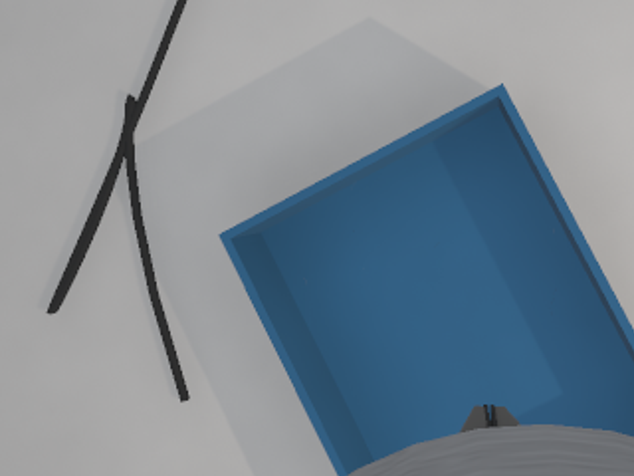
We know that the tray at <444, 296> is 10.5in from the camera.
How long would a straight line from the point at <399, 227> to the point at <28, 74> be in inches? About 7in.
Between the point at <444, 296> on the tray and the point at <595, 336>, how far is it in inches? About 2.5in.
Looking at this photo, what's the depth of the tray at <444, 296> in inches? 10.5in.
